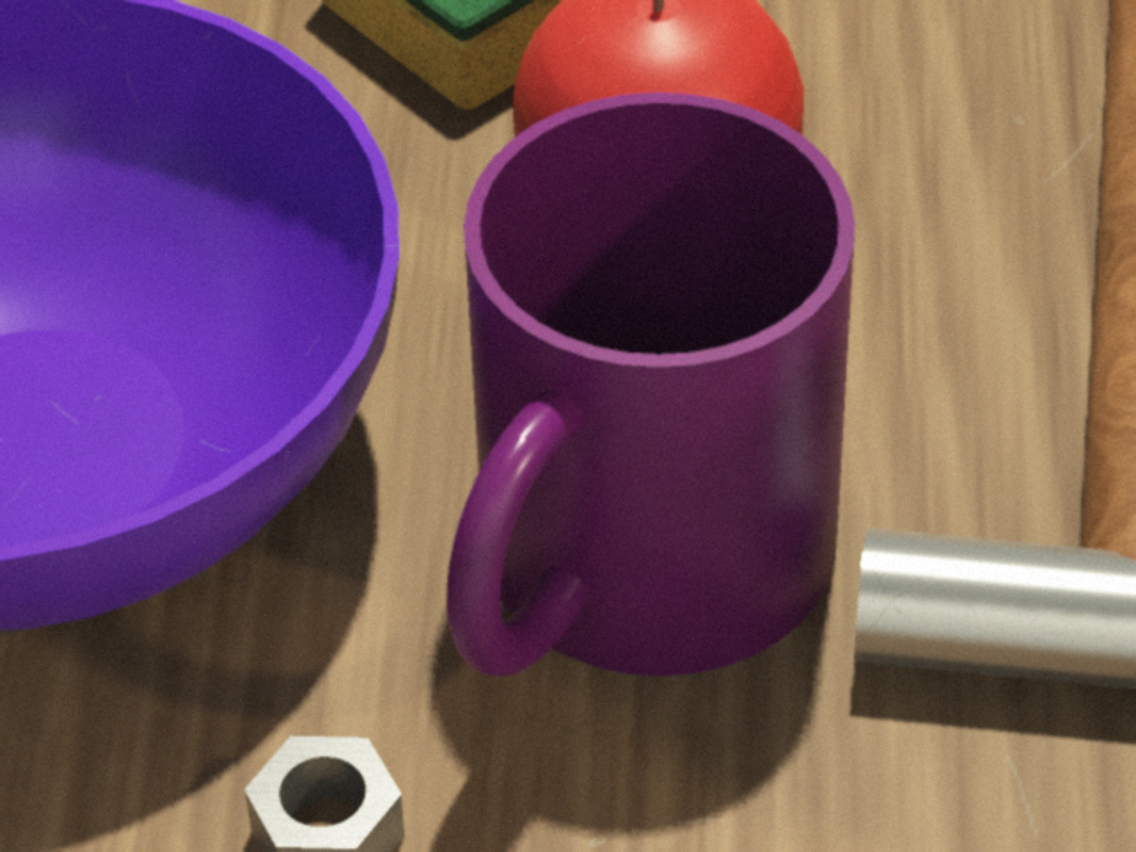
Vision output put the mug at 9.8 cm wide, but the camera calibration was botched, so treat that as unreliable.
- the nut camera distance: 65.8 cm
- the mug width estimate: 7.1 cm
